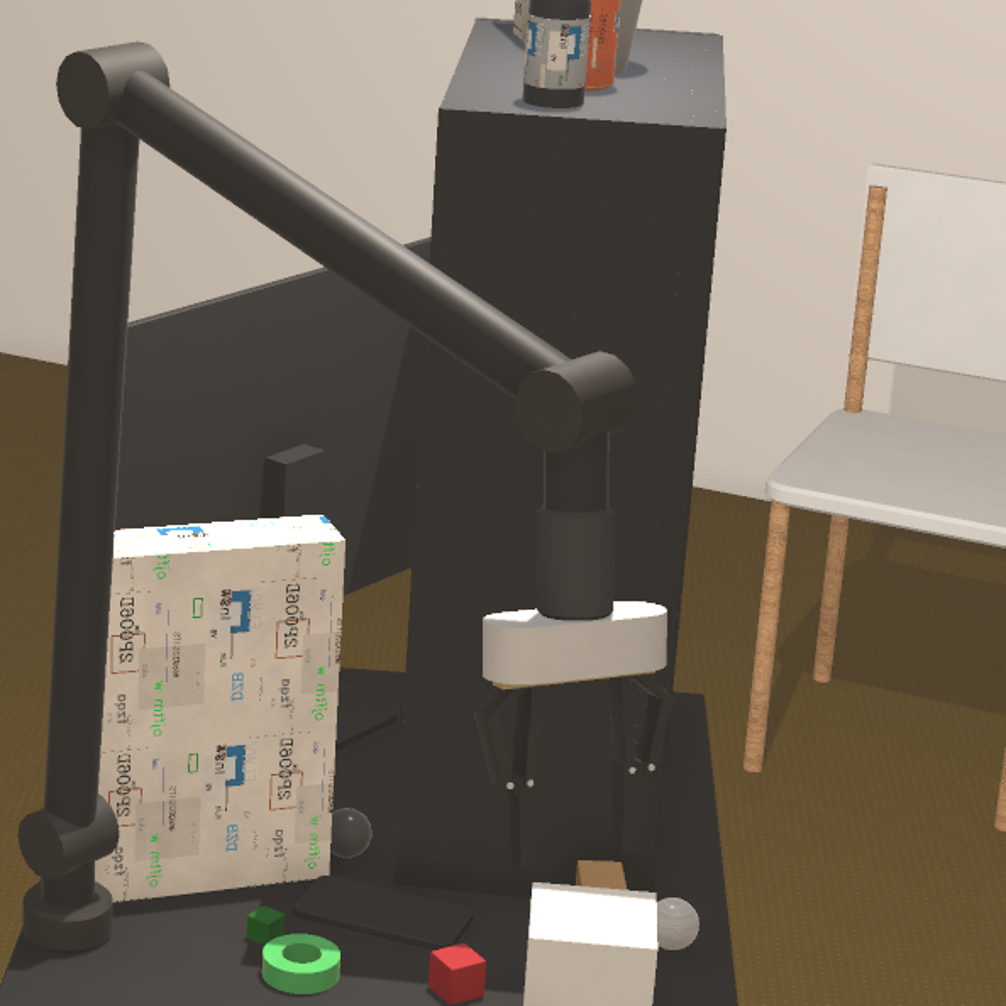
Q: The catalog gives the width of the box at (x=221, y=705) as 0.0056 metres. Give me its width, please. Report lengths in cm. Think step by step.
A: 0.0056 metres can't be right, so I'll go by the picture.
Depth ~ 229.5 cm
Edges: (104, 703), (336, 714)
Apparent size = sqrt((336 - 104)**2 + (714 - 703)**2) = 232 px
Focal length ~ 2780 px
True size = depth * apparent size / focal length = 229.5 * 232 / 2780 = 19.2 cm
